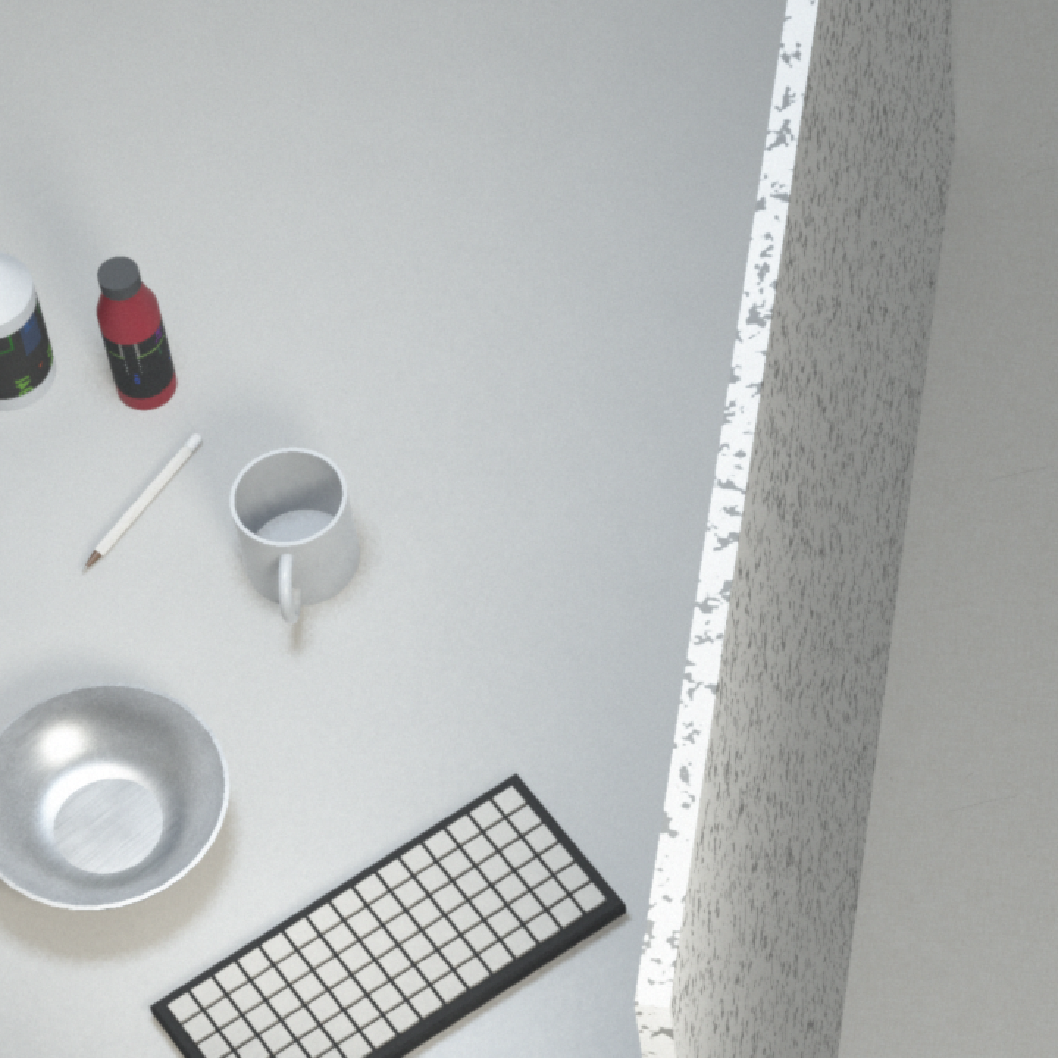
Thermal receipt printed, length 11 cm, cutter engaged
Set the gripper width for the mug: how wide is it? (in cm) 8 cm
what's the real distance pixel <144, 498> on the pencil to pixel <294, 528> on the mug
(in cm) 11 cm
